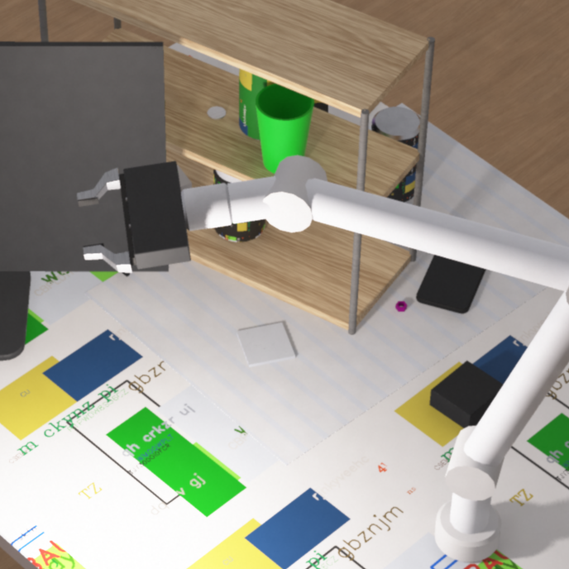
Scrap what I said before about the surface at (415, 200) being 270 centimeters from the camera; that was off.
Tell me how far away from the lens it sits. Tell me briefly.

Roughly 280 centimeters.

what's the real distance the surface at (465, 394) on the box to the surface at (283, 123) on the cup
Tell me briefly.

Close to 39 centimeters.

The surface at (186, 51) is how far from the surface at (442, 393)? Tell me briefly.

It's about 76 centimeters.

